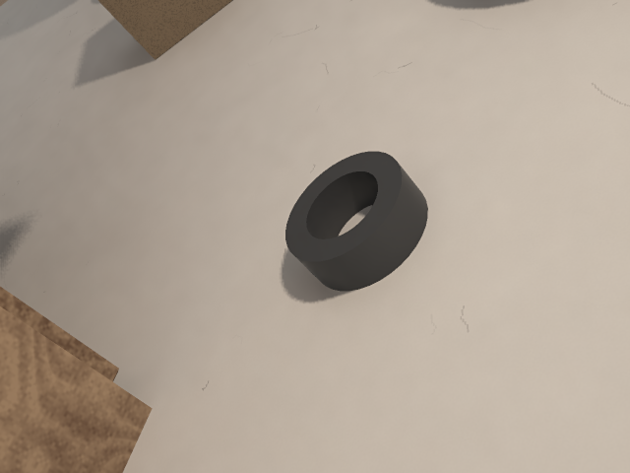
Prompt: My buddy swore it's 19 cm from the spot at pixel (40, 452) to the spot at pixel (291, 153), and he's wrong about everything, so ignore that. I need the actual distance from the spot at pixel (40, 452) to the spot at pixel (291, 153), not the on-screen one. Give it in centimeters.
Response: around 17.4 cm

